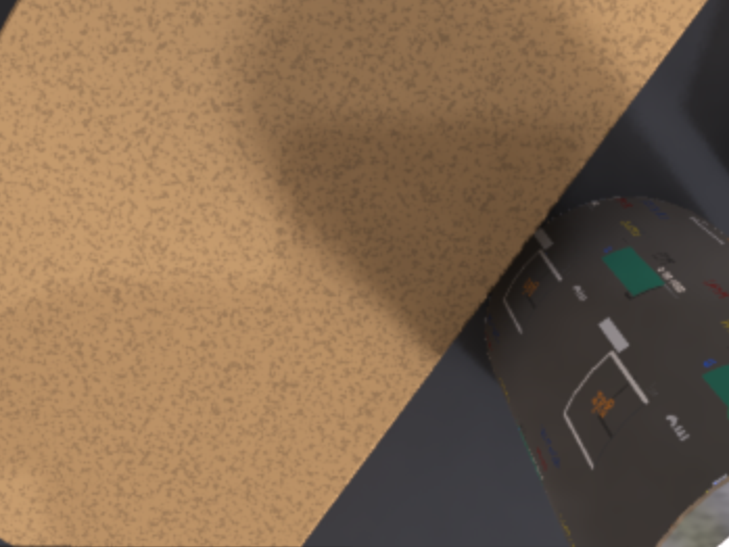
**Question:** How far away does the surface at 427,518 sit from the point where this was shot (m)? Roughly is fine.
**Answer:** 0.29 m

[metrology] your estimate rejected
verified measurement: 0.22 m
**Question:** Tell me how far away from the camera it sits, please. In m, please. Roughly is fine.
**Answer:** 0.22 m

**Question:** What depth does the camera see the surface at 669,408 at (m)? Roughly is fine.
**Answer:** 0.13 m

